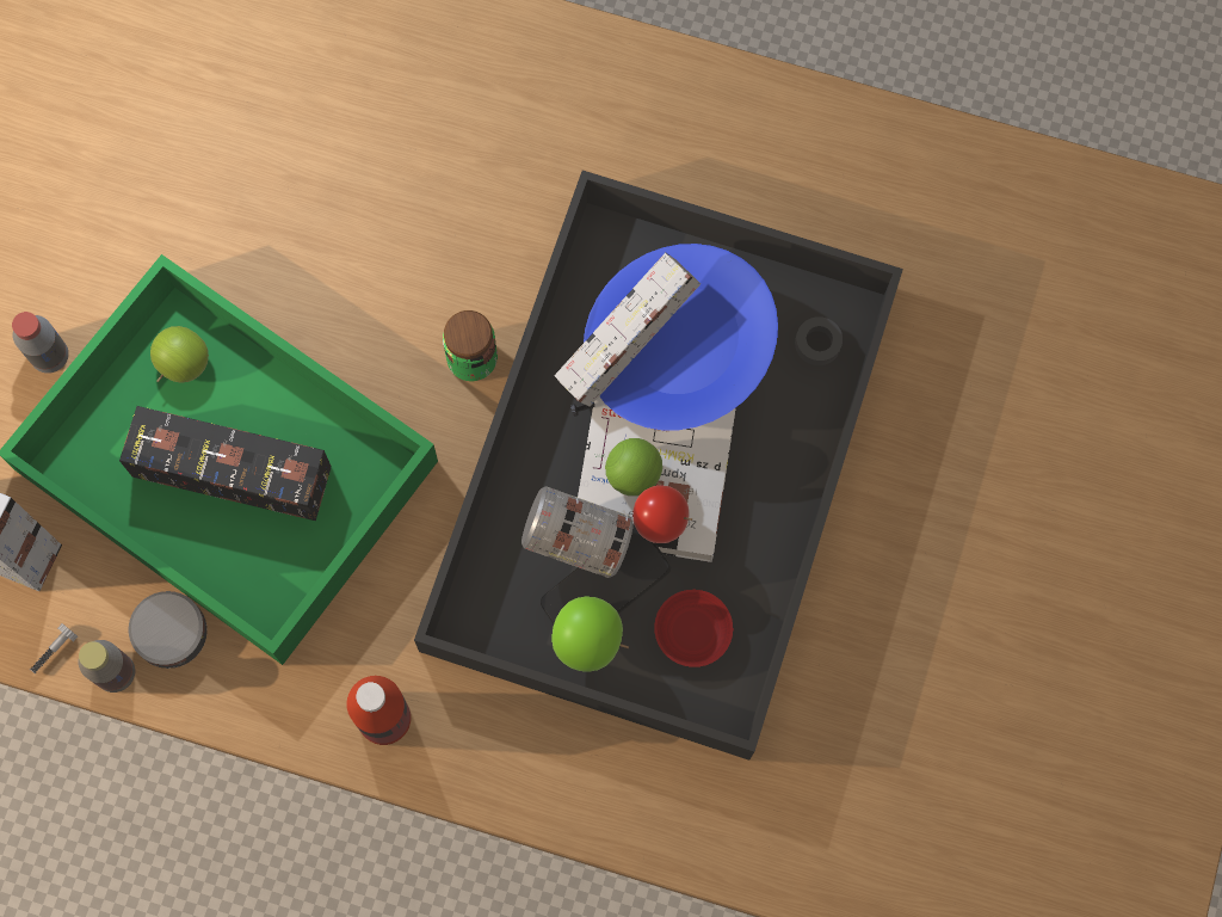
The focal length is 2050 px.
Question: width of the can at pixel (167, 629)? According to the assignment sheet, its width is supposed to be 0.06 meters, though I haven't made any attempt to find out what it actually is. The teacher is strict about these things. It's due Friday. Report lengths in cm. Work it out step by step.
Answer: Distance ≈ 234.4 cm
Edge pixels: (140, 602), (195, 657)
Size in pixels = √((195 - 140)² + (657 - 602)²) = 78 px
Physical size = distance · size in pixels / focal length = 234.4 · 78 / 2050 = 8.9 cm
